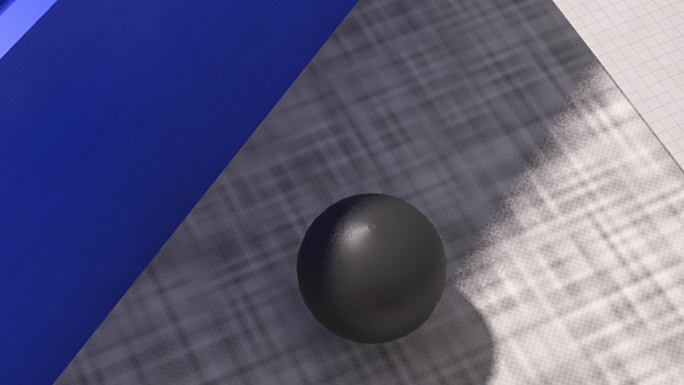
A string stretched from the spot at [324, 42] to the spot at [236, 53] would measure 62 mm.
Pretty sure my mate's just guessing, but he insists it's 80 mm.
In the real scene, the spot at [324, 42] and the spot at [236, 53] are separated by 62 mm, point to point.
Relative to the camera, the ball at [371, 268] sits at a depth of 354 mm.
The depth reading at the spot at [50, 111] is 315 mm.
